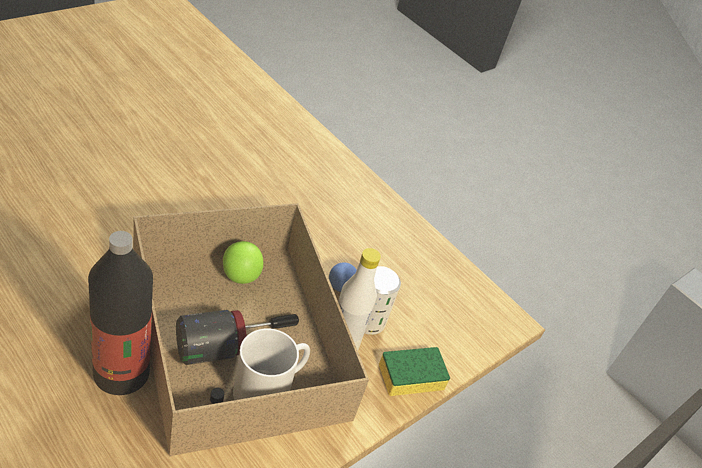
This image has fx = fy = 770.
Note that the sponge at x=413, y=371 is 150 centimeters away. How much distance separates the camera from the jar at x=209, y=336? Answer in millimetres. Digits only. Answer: 1405
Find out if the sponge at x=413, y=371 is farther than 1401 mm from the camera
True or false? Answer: True
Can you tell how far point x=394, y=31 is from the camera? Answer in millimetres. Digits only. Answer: 4346
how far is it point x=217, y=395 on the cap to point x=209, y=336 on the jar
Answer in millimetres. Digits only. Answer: 109
